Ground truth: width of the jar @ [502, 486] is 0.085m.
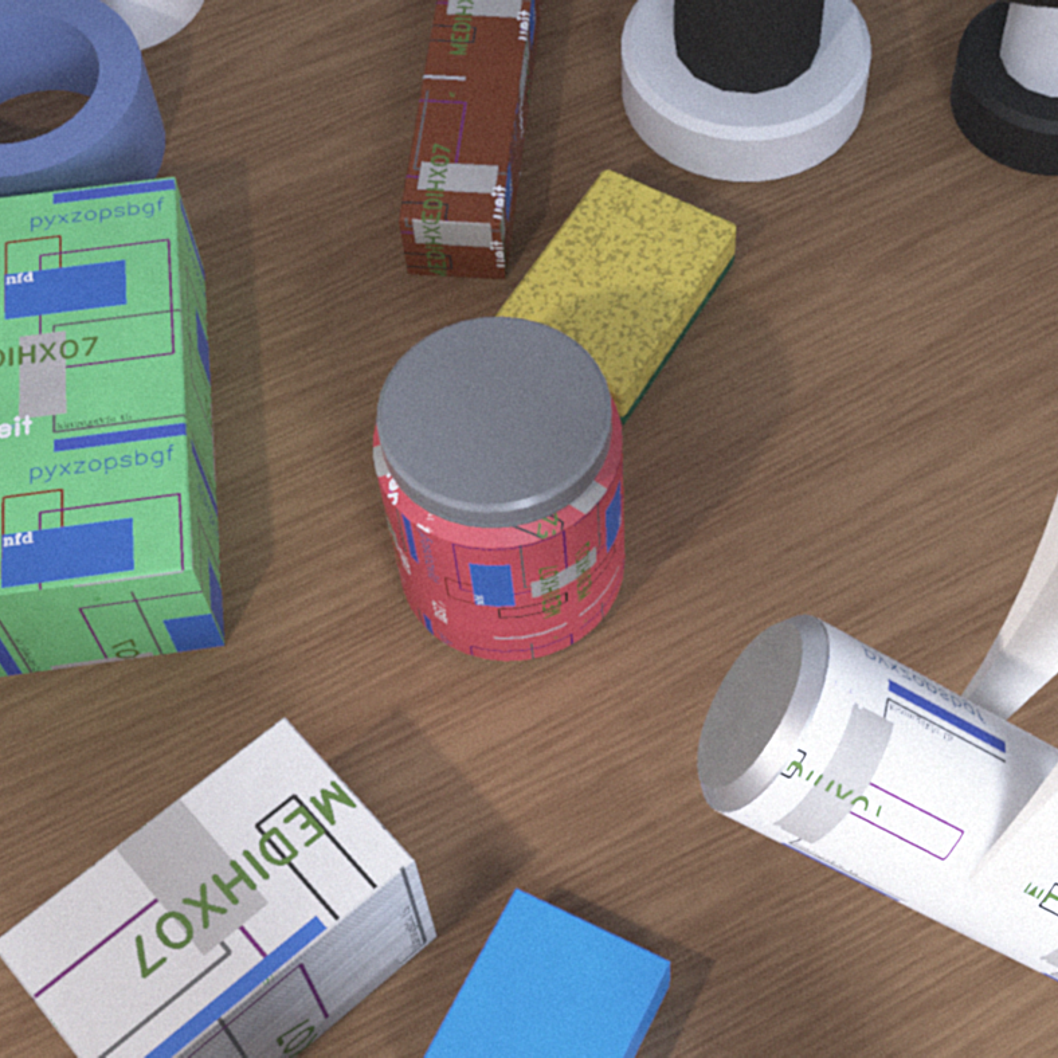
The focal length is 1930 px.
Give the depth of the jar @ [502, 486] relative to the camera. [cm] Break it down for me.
Physical size = 8.5 cm (given)
Endpoints: (379, 491), (622, 486)
Apparent size = sqrt((622 - 379)^2 + (491 - 486)^2) = 243 px
Depth = focal length * physical size / apparent size = 1930 * 8.5 / 243 = 67.5 cm
